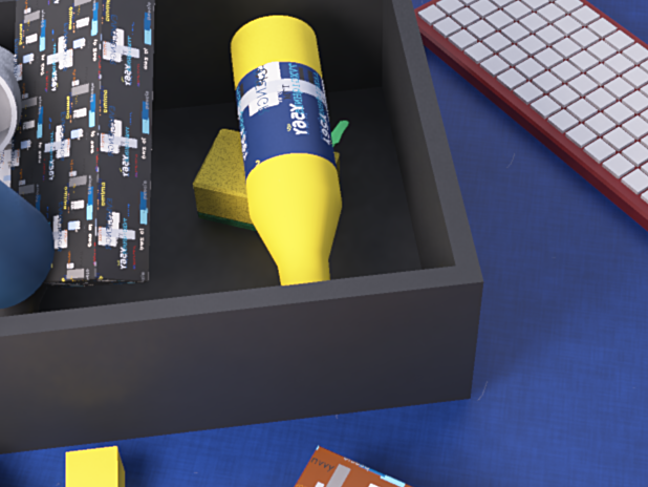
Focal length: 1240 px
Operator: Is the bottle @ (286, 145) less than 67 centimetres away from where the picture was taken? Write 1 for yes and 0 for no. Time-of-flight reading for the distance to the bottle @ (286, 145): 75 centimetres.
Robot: 0.
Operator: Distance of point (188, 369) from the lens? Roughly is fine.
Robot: 68 centimetres.
